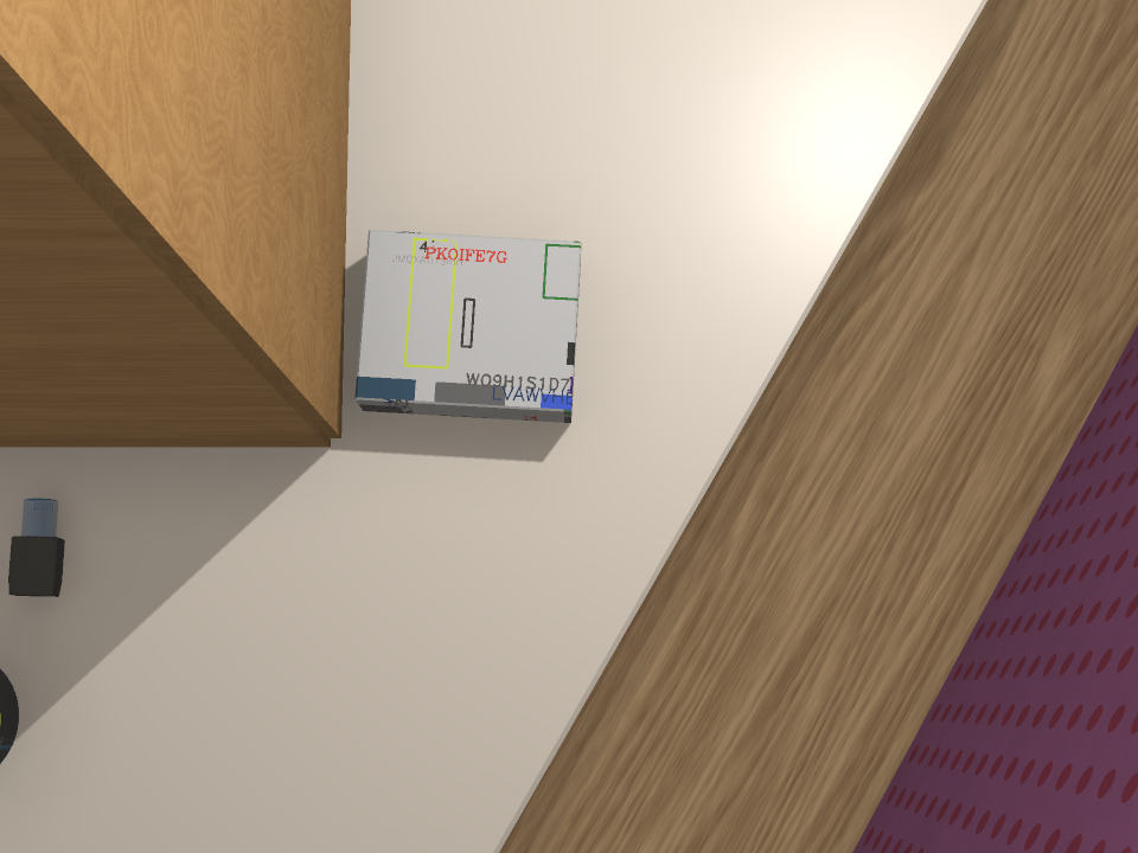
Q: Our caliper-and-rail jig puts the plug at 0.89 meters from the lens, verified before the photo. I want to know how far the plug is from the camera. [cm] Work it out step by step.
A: Distance from the camera = 89.0 cm, as given
No estimate is needed, so the answer is 89.0 cm.
